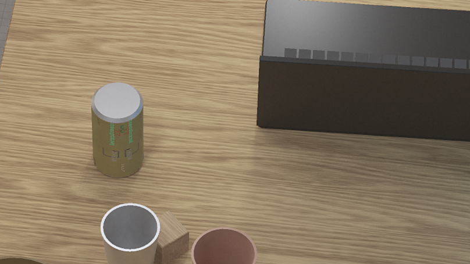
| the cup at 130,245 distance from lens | 3.06m |
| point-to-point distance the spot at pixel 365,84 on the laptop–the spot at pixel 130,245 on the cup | 0.36m |
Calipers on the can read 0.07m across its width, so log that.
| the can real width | 0.07m |
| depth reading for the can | 3.3m |
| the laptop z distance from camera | 3.28m |
